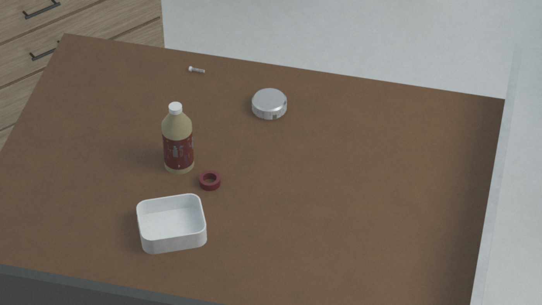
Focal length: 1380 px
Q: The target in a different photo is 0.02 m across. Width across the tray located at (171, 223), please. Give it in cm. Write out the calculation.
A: Depth ~ 311.1 cm
Edge pixels: (139, 228), (204, 218)
Size in the image = sqrt((204 - 139)**2 + (228 - 218)**2) = 66 px
Real size = depth * size in the image / focal length = 311.1 * 66 / 1380 = 14.9 cm
